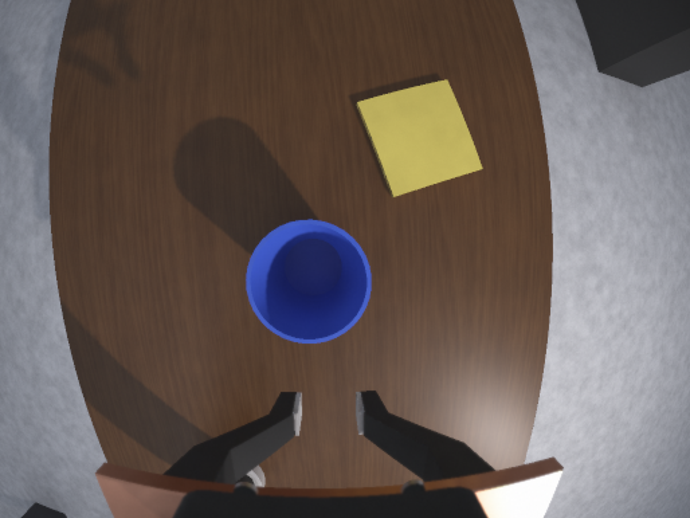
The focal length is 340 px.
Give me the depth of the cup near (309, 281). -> 30.5 cm.
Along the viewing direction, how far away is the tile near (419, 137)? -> 29.3 cm.
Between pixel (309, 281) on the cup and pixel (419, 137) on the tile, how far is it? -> 16.5 cm.
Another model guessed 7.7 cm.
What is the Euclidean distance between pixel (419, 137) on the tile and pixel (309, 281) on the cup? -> 16.5 cm.
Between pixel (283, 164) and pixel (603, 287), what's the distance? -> 131 cm.
